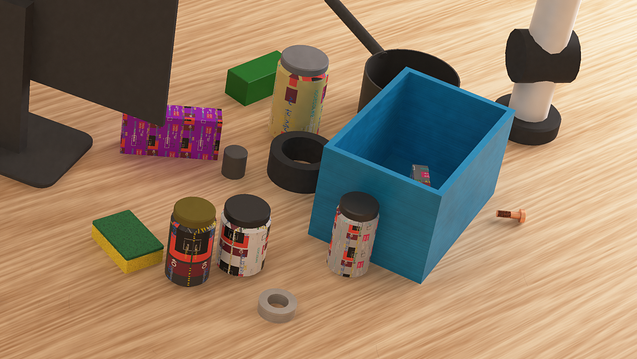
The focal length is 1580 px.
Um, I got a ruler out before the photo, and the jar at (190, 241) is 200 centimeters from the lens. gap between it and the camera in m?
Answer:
2 metres
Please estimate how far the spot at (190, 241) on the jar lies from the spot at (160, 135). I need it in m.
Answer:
about 0.3 metres
